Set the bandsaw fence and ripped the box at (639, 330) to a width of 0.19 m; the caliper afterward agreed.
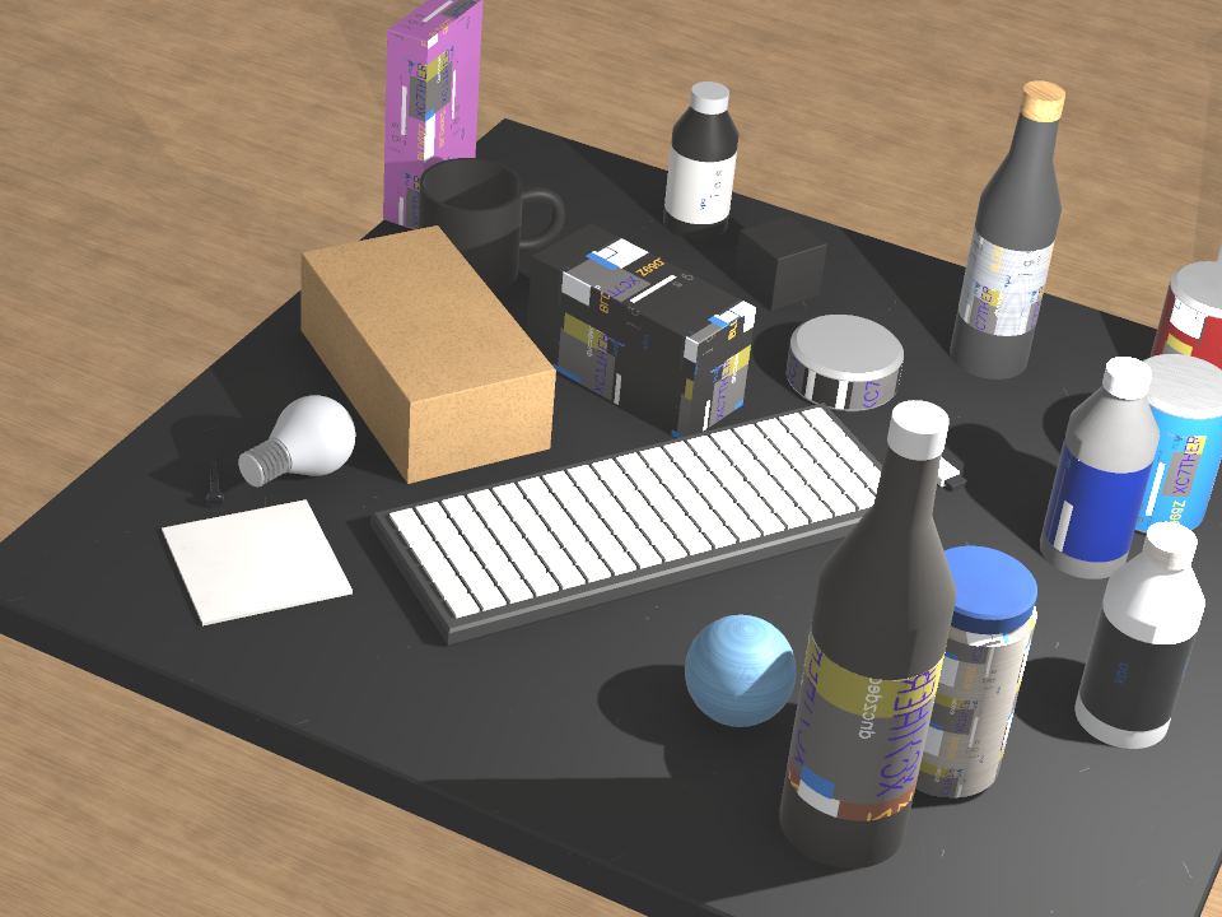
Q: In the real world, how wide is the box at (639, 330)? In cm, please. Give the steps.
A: Physical size: about 19.0 cm (as stated)
There's nothing to calculate: the width is 19.0 cm.
